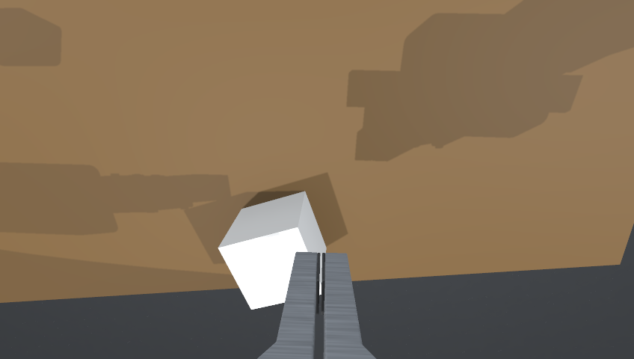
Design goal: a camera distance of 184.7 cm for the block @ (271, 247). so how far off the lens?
~17.9 cm
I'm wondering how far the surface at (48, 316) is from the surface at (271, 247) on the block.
~220.9 cm
